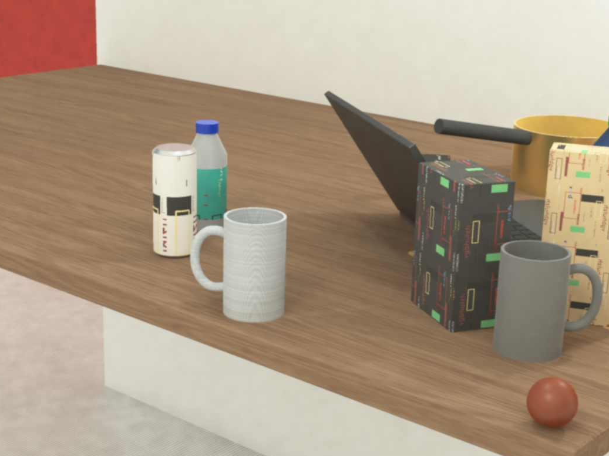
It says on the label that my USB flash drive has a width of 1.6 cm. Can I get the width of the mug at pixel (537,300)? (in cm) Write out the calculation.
Depth ~ 114.7 cm
Endpoints: (497, 298), (600, 306)
Size in pixels = sqrt((600 - 497)**2 + (306 - 298)**2) = 103 px
Focal length ~ 1160 px
Actual size = depth * size in pixels / focal length = 114.7 * 103 / 1160 = 10.2 cm
